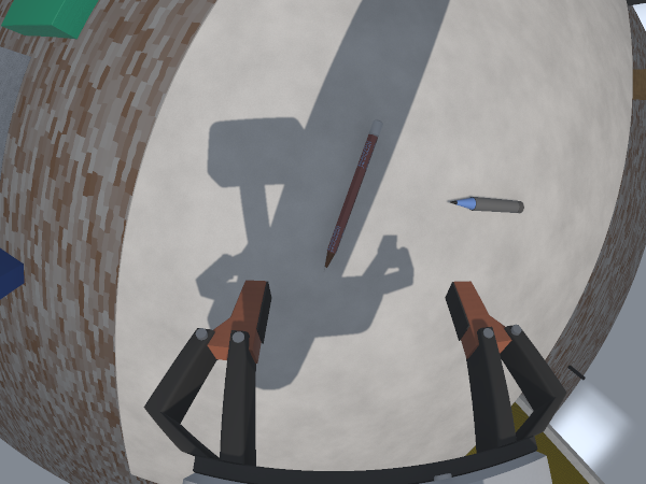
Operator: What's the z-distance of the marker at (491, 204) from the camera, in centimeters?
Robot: Somewhere near 20.4 centimeters.
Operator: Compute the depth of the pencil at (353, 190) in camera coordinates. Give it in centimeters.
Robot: I'd estimate 18.7 centimeters.
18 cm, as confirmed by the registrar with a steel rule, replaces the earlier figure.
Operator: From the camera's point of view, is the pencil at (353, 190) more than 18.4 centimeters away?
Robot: No
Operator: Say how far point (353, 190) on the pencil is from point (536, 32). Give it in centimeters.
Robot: I get 27.4 centimeters.
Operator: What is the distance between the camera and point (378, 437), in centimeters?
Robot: That's 27.5 centimeters.
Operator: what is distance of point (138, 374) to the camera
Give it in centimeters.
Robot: The camera is 19.9 centimeters from point (138, 374).
